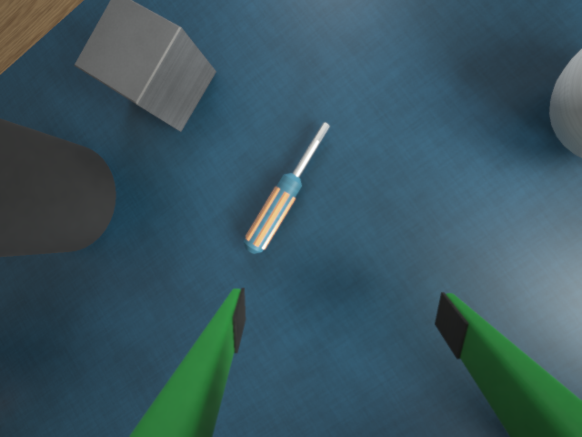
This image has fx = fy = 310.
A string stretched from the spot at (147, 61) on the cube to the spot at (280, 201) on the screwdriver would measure 8.7cm.
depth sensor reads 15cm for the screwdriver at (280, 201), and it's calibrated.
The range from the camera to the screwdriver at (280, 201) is 15cm.
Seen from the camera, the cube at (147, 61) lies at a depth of 13.5cm.
